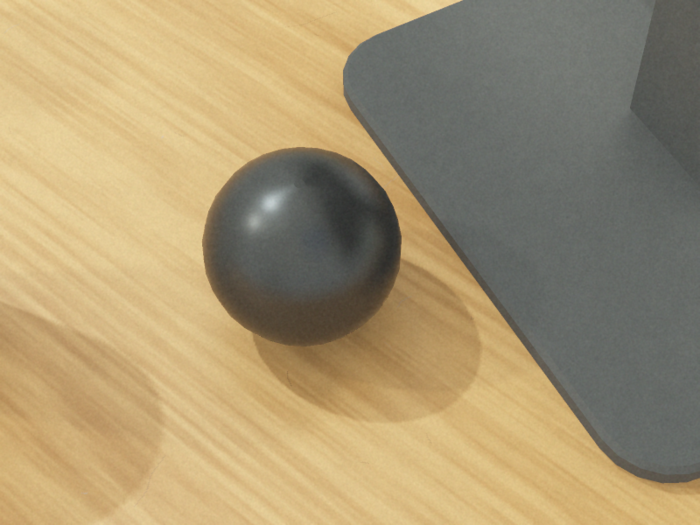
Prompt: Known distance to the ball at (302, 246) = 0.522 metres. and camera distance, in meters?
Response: 0.522 metres

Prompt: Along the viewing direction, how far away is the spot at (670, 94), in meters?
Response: about 0.605 metres

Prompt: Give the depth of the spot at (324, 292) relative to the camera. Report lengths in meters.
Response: about 0.527 metres

